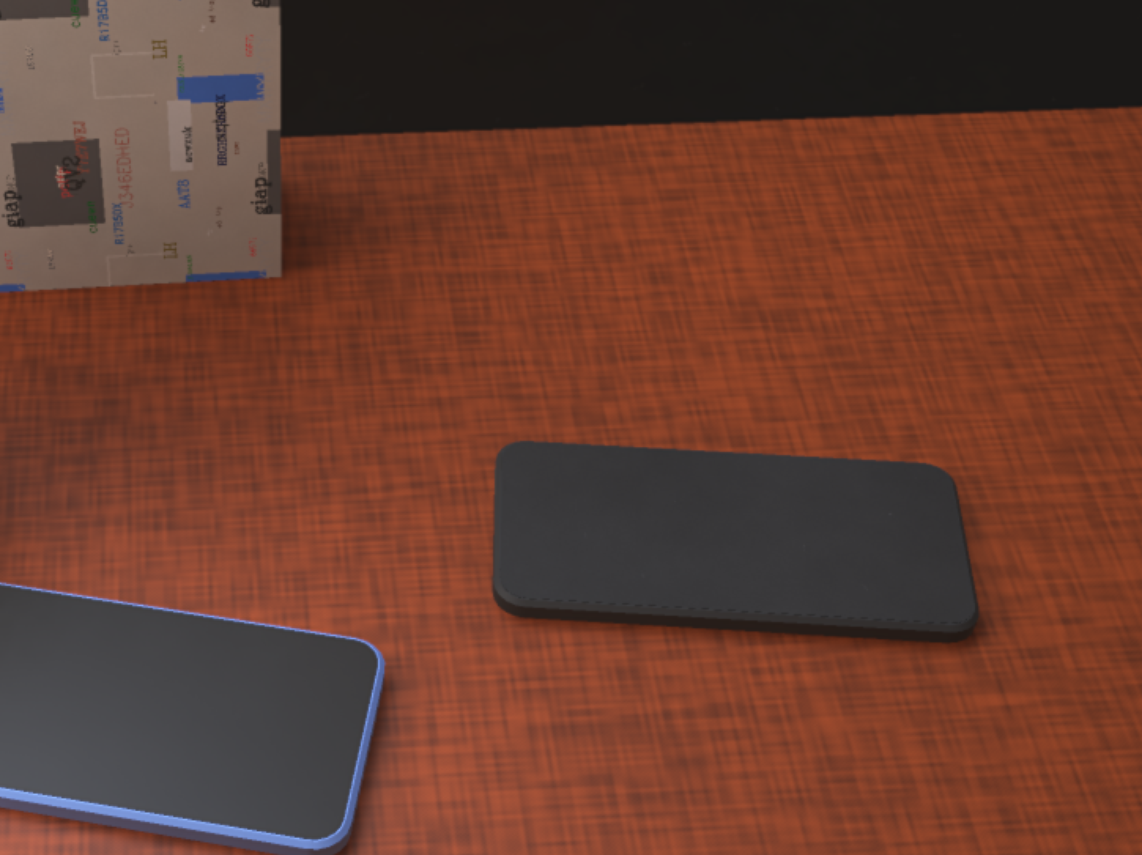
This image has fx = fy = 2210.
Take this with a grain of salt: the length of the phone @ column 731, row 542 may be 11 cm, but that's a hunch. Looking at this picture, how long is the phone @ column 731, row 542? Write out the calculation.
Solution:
Distance from the camera ≈ 67.3 cm
Opposite edges: (493, 528), (968, 554)
Size in pixels = √((968 − 493)² + (554 − 528)²) = 476 px
Physical size = distance from the camera × size in pixels / focal length = 67.3 × 476 / 2210 = 14.5 cm
